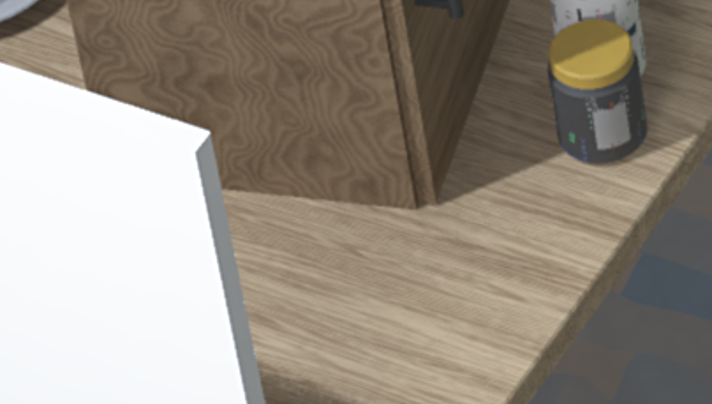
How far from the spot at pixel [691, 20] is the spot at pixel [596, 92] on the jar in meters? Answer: Around 0.18 m.
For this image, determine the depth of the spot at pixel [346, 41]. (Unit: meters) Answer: The camera is 5.02 m from the spot at pixel [346, 41].
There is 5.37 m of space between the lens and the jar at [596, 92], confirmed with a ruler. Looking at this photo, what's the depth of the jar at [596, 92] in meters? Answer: It's 5.37 m away.
